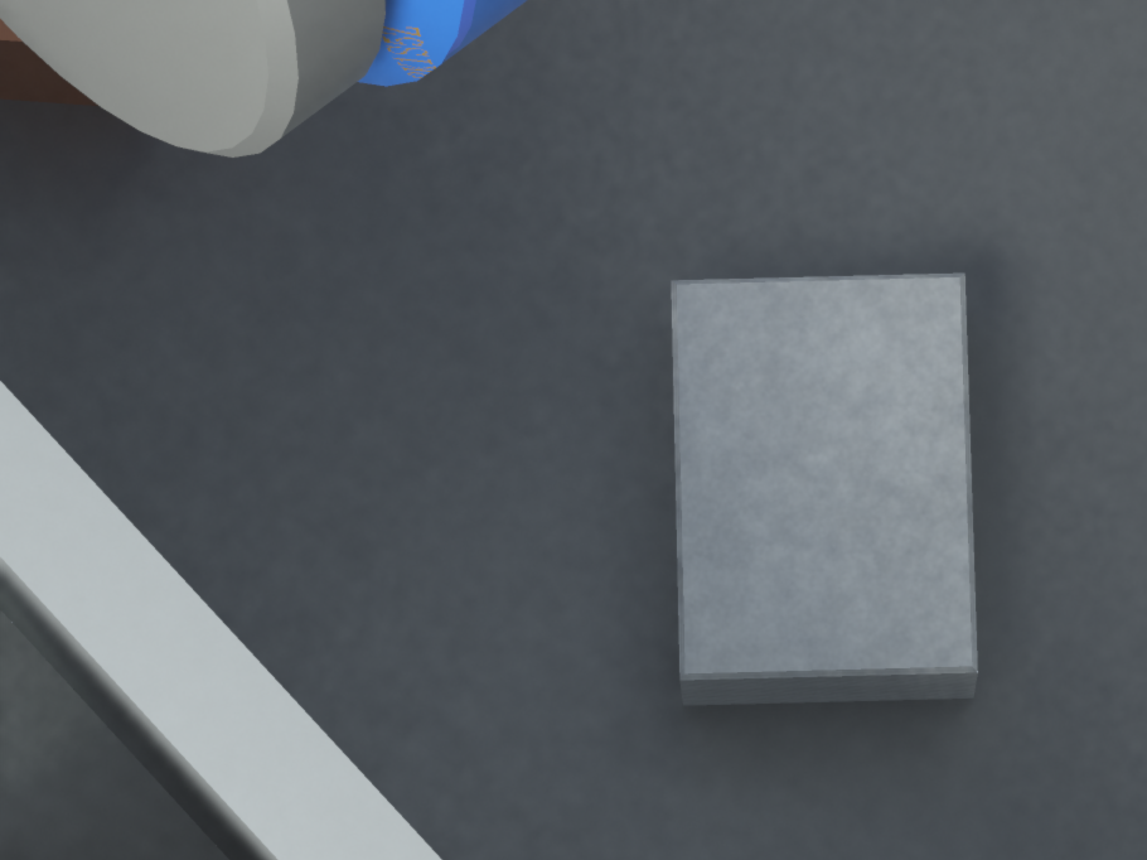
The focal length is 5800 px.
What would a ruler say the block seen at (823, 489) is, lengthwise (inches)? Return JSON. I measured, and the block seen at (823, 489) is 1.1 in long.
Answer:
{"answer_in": 1.1}
